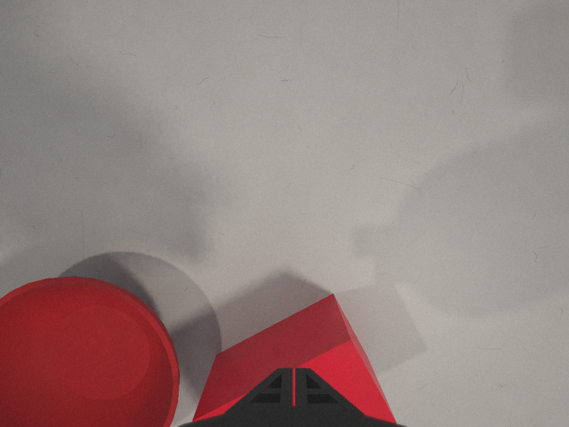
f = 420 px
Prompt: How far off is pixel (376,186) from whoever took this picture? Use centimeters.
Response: about 22.7 centimeters

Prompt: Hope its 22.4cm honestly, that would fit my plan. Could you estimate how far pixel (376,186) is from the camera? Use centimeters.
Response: about 22.7 centimeters

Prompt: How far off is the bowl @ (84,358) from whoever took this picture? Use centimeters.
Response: about 23.3 centimeters

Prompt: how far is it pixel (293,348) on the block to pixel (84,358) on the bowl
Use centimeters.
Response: about 12.6 centimeters

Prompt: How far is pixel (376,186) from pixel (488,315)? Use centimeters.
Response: about 9.8 centimeters

